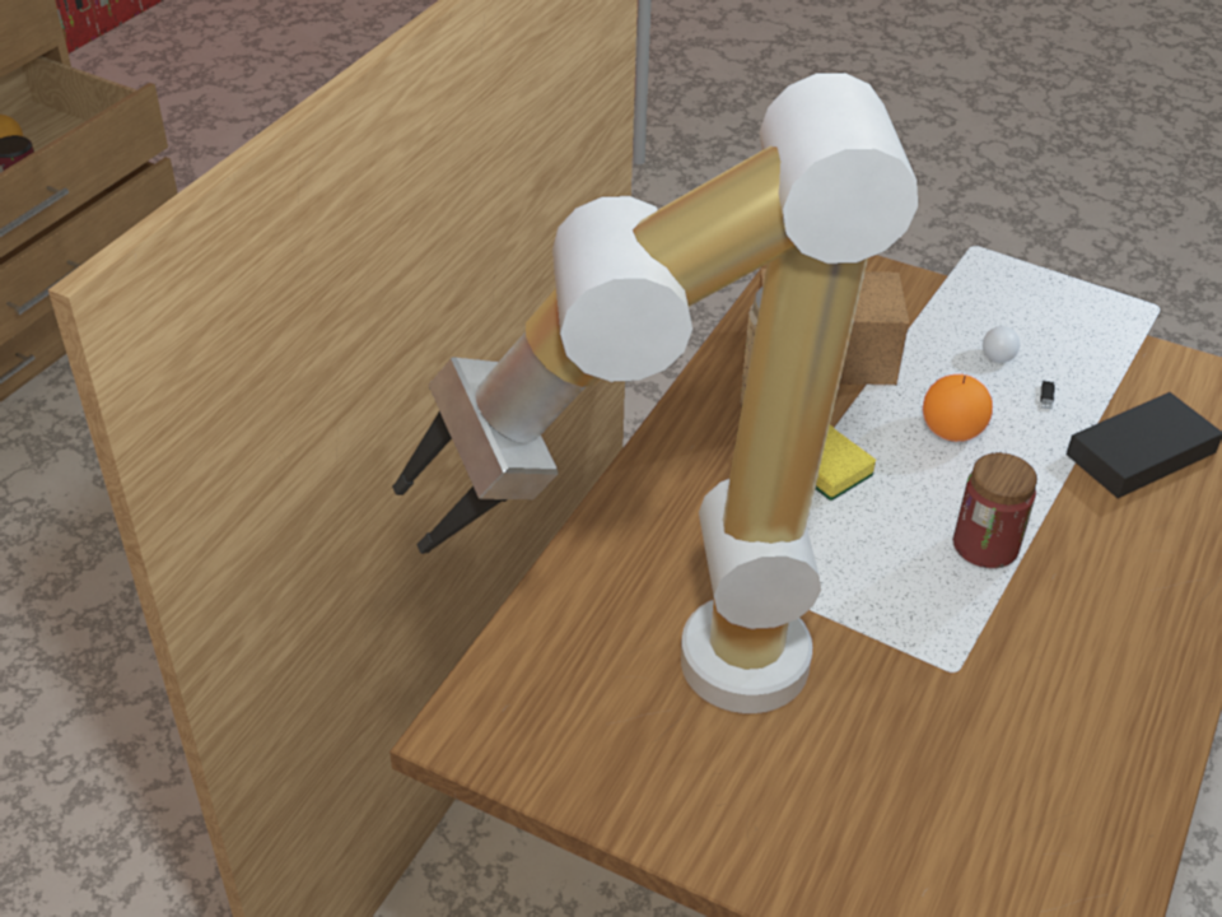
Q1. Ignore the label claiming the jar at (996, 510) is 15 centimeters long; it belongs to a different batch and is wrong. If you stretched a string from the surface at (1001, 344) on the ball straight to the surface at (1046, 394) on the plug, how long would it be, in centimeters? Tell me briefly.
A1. About 8 centimeters apart.

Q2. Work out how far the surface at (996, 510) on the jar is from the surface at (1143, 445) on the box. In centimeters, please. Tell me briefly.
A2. Estimated: 26 centimeters.

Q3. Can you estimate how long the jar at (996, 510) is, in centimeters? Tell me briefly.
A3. That's around 12 centimeters.

